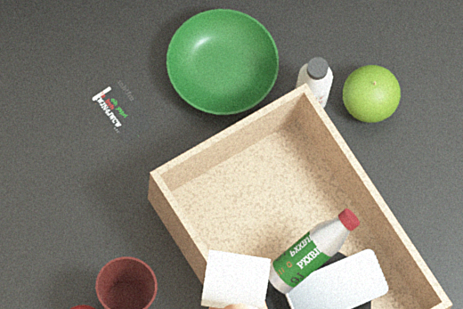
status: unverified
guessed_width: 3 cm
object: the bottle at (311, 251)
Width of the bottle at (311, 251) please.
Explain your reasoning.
Depth ≈ 373.0 cm
Opposite edges: (302, 236), (324, 262)
Size in pixels = √((324 − 302)² + (262 − 236)²) = 34 px
Focal length ≈ 2680 px
True size = depth × size in pixels ÷ focal length = 373.0 × 34 ÷ 2680 = 4.7 cm
